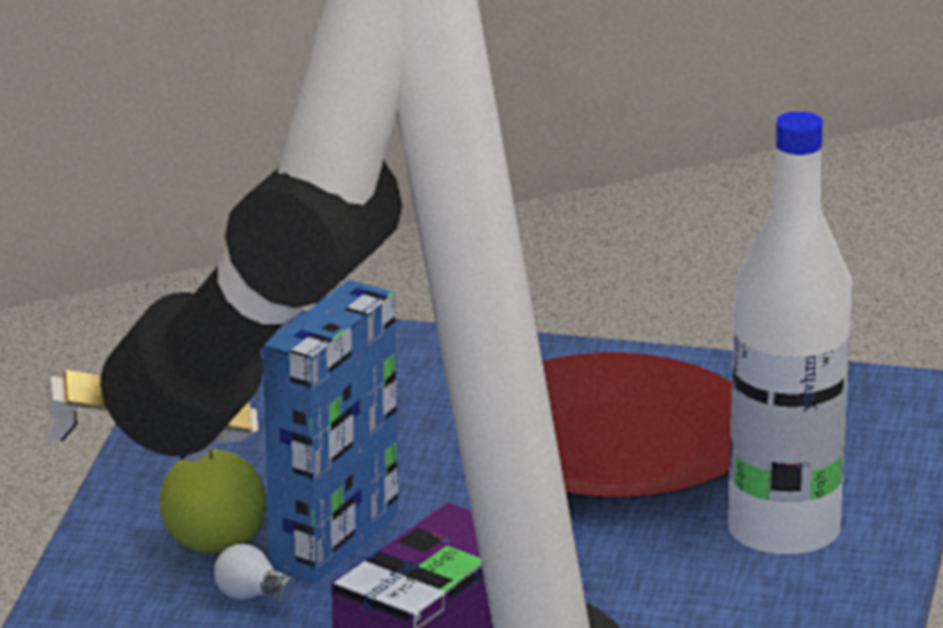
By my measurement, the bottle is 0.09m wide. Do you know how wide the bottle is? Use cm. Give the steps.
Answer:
True span = 9.0 cm, as given
No estimate is needed, so the answer is 9.0 cm.
